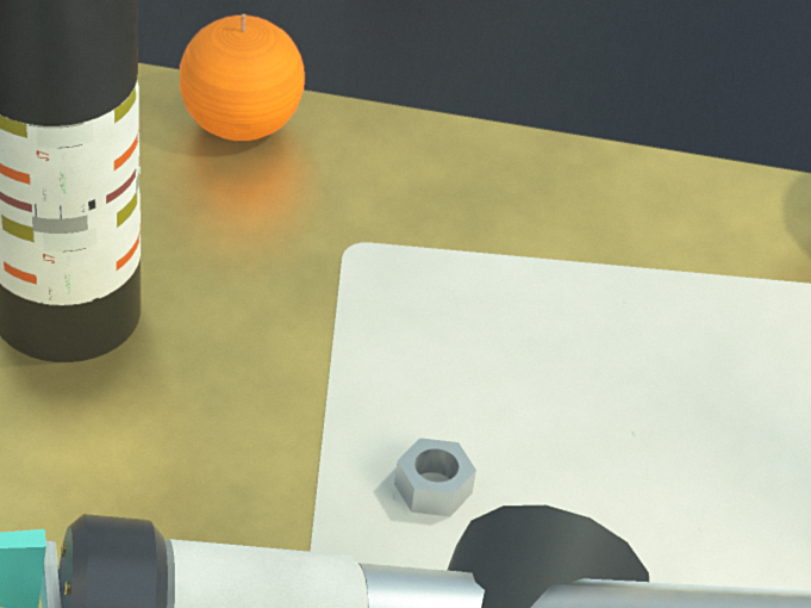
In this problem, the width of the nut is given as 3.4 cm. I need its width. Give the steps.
Real span: about 3.4 cm (from the question)
There's nothing to calculate: the width is 3.4 cm.
